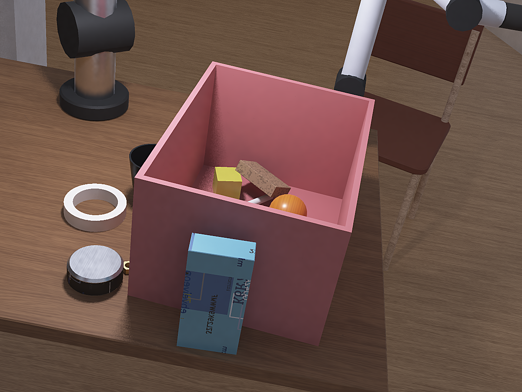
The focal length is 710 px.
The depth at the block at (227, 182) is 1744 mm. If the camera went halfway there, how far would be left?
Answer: 872 mm
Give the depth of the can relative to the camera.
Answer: about 1443 mm
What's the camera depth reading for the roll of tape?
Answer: about 1594 mm
